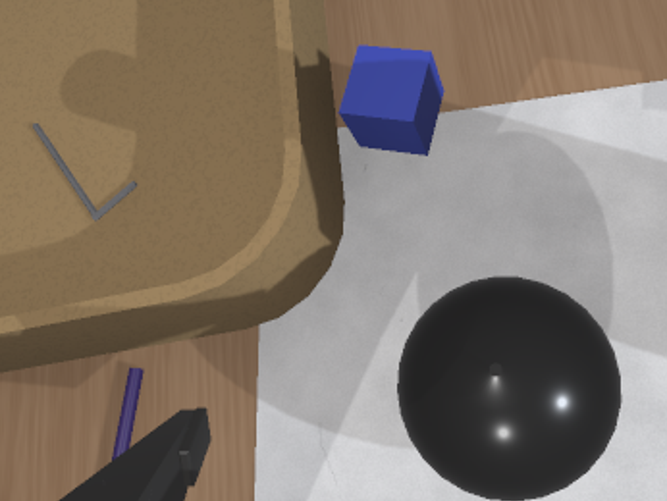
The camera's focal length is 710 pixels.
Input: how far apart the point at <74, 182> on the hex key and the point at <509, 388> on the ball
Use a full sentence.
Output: From the point at <74, 182> on the hex key to the point at <509, 388> on the ball it is 22 cm.
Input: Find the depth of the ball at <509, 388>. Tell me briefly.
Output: The ball at <509, 388> sits 18 cm from the camera.
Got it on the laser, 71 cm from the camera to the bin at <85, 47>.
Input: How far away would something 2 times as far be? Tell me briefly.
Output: That would be 142 cm.
